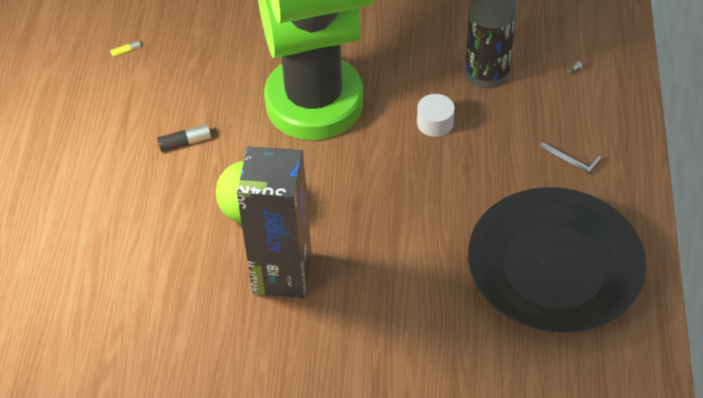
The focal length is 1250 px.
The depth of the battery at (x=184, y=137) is 1.68 metres.
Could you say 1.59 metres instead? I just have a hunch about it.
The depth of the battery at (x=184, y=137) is 1.68 metres.
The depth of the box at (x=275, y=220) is 1.42 metres.
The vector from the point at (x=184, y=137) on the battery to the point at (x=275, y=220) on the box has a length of 0.32 metres.
